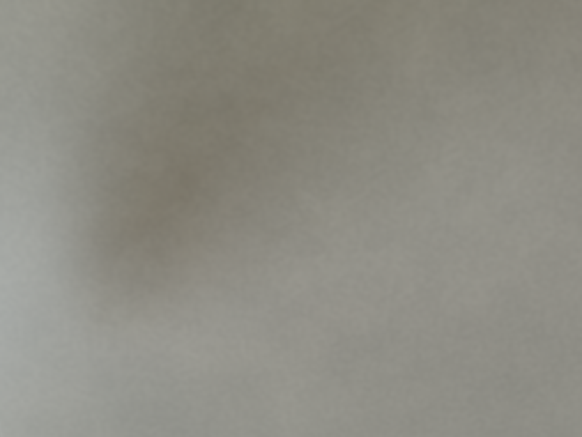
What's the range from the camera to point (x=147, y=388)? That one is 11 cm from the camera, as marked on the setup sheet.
11 cm.
